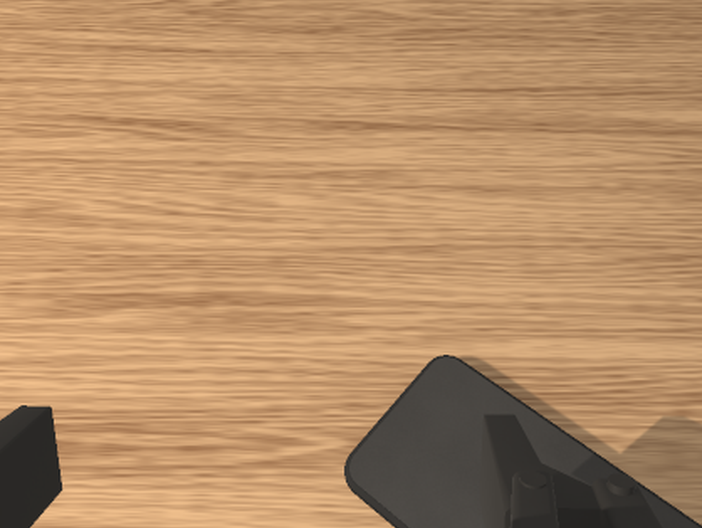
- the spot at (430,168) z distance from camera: 35 cm
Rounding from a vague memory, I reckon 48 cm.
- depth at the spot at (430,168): 35 cm
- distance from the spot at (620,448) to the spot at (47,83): 36 cm
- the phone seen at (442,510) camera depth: 24 cm
